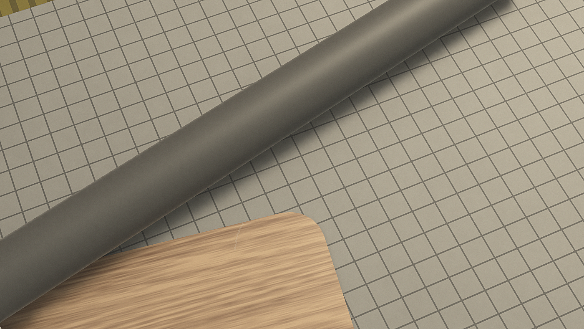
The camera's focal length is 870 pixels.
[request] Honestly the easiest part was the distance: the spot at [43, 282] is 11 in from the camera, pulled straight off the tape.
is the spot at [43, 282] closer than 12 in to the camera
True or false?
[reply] true
